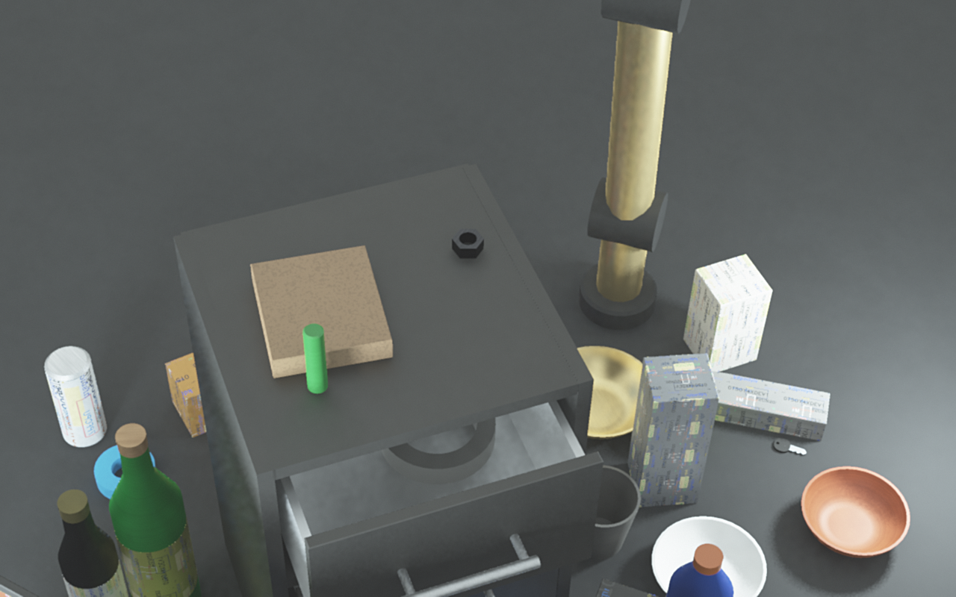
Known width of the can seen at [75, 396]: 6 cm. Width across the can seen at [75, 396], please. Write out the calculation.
True size = 6.0 cm (your figure)
There's nothing to calculate: the width is 6.0 cm.
